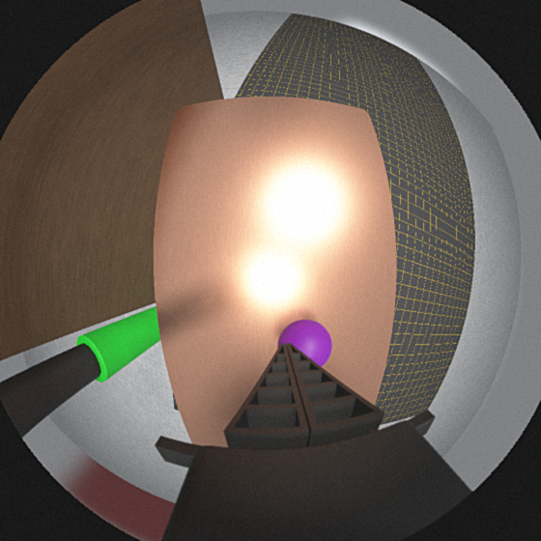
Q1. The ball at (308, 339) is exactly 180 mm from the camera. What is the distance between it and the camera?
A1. 180 mm.

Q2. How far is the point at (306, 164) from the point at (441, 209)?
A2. About 286 mm.

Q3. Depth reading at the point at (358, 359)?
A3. About 243 mm.

